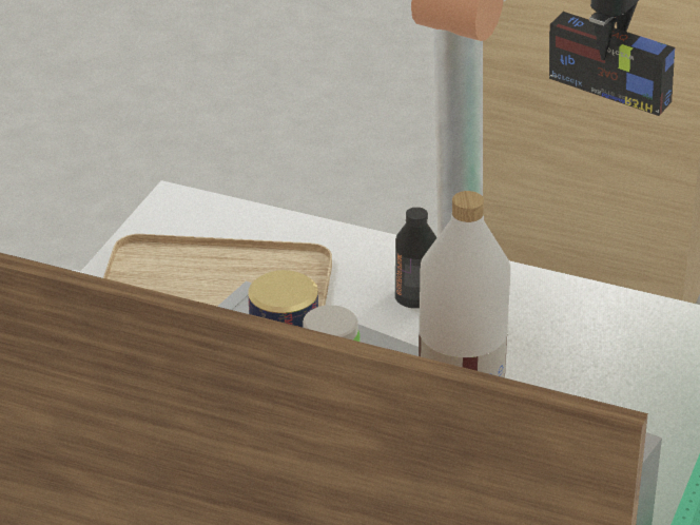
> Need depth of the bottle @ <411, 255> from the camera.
roughly 9 ft
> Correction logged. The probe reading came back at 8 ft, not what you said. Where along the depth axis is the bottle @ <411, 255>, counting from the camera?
8 ft
